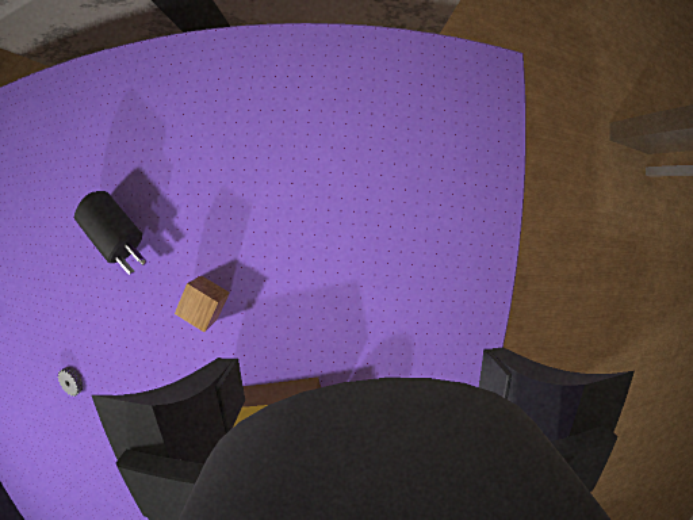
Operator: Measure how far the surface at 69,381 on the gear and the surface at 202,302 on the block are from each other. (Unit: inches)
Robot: From the surface at 69,381 on the gear to the surface at 202,302 on the block it is 7.5in.
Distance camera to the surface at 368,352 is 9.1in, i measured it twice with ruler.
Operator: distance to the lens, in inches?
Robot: The range from the camera to the surface at 368,352 is 9.1in.
